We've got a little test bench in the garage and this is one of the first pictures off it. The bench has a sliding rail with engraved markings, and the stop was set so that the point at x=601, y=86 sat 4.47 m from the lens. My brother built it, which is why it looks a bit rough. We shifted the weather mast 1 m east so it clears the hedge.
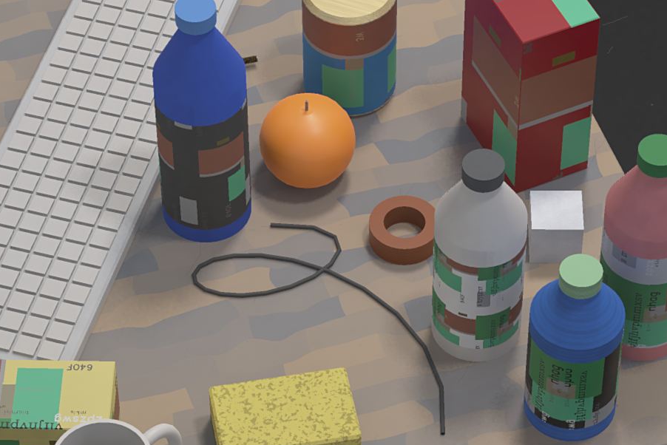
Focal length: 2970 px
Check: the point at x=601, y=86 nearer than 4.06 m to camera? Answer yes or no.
No.
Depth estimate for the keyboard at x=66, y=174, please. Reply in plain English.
The camera is 2.85 m from the keyboard at x=66, y=174.
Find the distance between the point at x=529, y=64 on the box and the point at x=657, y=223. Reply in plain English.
Straight line: 0.22 m.
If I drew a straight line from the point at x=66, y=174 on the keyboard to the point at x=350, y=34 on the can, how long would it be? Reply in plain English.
0.3 m
